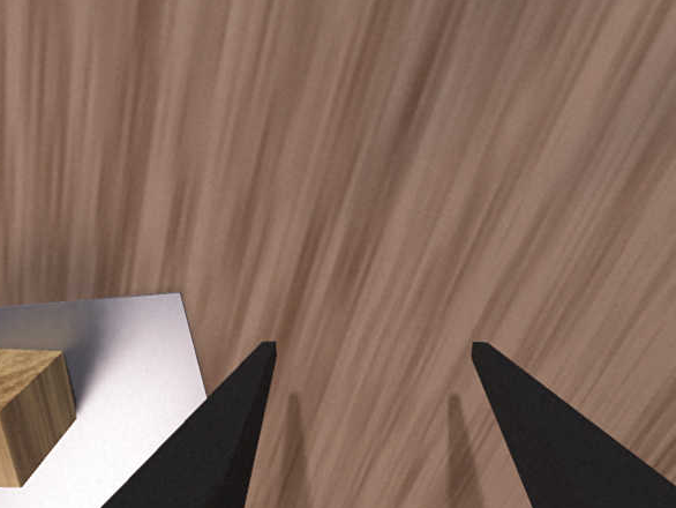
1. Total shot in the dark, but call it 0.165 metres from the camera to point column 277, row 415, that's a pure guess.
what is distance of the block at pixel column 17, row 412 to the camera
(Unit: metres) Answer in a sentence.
The block at pixel column 17, row 412 sits 0.146 metres from the camera.
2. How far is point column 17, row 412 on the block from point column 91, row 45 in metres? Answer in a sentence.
Taking depth into account, point column 17, row 412 on the block and point column 91, row 45 are 0.126 metres apart.
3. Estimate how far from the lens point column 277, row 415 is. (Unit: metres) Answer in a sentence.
The z-distance from the camera to point column 277, row 415 is 0.183 metres.
